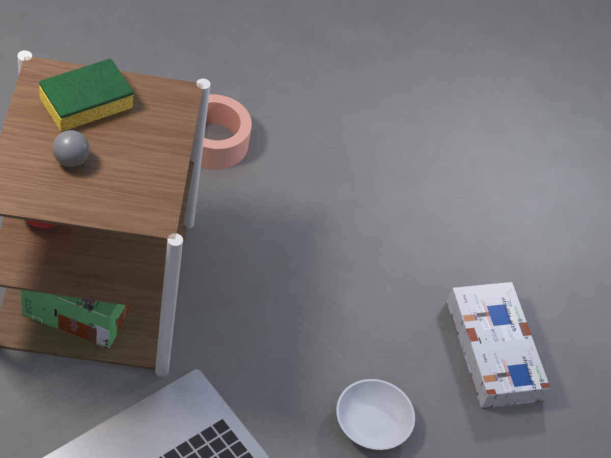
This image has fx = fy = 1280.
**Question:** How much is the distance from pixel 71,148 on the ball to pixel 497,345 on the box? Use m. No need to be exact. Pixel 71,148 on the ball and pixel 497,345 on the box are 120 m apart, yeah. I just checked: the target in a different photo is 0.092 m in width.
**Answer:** Roughly 0.7 m. The 120 m figure must have the wrong number or unit.

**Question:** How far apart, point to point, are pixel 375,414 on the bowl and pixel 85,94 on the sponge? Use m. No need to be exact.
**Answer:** 0.6 m

